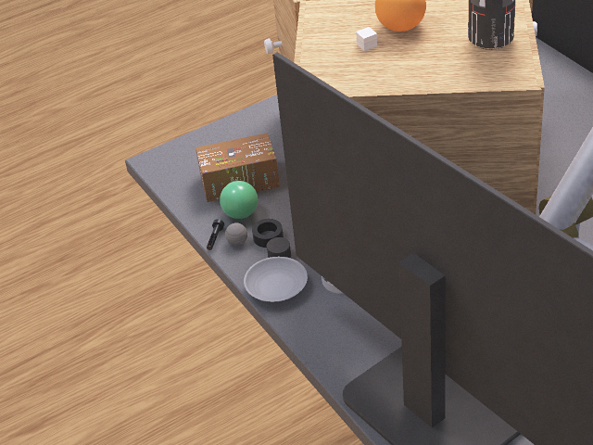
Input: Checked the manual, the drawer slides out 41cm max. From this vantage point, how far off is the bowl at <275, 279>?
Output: 180cm
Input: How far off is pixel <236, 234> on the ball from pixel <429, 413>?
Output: 48cm
